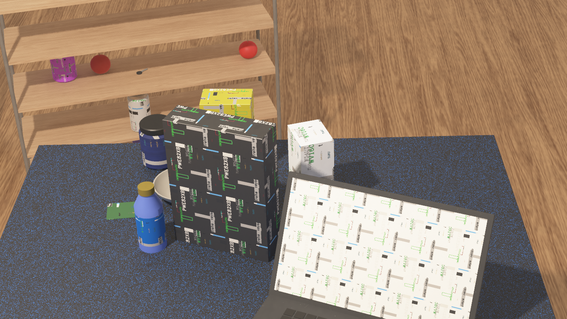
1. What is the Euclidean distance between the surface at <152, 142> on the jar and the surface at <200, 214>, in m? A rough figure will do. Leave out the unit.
0.3
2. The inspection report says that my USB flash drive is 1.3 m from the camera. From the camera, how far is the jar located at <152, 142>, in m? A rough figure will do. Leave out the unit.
2
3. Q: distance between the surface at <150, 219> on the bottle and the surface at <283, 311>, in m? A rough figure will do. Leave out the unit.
0.3
